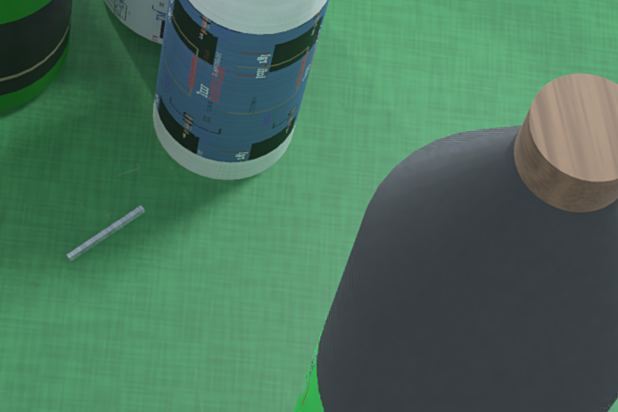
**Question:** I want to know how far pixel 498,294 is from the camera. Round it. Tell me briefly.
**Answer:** Roughly 50 cm.

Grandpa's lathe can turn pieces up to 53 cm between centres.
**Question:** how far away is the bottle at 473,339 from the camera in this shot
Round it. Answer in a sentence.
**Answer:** The depth is 50 cm.

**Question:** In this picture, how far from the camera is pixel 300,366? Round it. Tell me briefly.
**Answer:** 77 cm or so.

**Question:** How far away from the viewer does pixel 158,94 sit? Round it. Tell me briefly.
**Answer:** Estimated at 79 cm.

